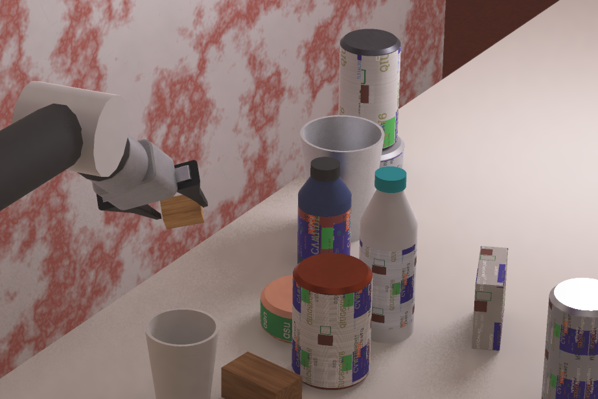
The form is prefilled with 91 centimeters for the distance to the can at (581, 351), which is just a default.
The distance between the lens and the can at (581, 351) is 198 centimeters.
